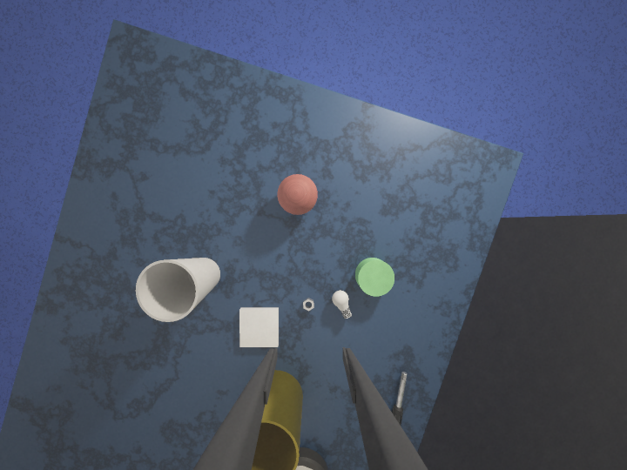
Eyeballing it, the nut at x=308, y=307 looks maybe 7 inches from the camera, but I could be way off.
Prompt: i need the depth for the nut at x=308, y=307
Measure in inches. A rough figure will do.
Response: 16 inches

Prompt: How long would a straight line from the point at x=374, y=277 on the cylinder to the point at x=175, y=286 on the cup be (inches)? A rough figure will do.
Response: 11 inches

